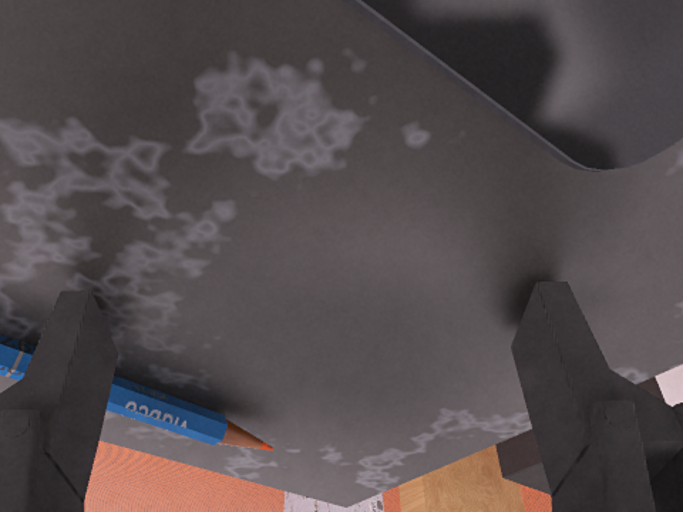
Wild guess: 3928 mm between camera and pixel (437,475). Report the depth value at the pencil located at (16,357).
The camera is 139 mm from the pencil located at (16,357).
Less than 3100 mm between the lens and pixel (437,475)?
Yes.
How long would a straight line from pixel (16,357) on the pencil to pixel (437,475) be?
Straight line: 2028 mm.
